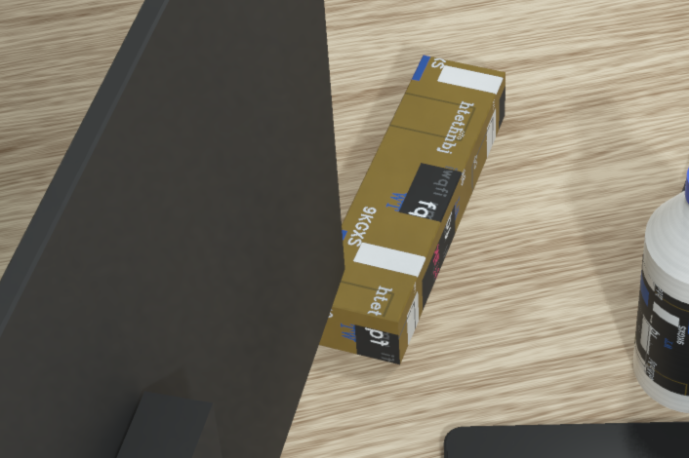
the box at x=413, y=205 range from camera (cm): 104.3
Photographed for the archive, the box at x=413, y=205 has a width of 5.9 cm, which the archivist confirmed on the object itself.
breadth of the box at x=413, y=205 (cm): 5.9
